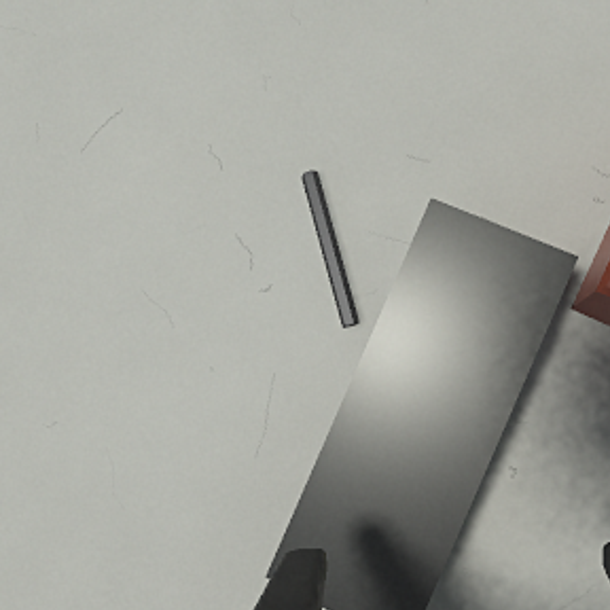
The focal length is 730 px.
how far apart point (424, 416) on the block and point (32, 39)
142 mm
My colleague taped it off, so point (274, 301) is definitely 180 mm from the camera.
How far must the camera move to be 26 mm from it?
154 mm
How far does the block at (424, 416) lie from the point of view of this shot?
149 mm
